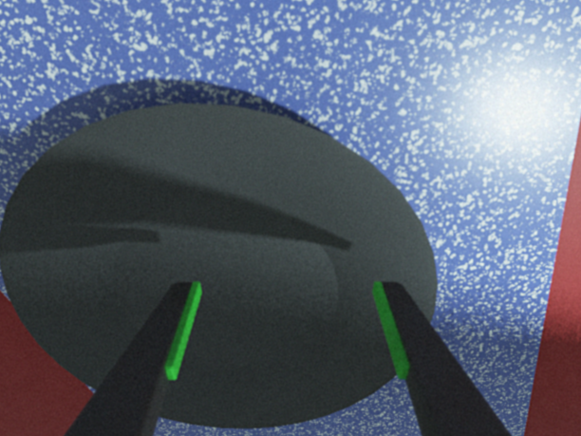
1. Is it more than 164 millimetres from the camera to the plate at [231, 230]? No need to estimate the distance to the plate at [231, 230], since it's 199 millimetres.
Yes
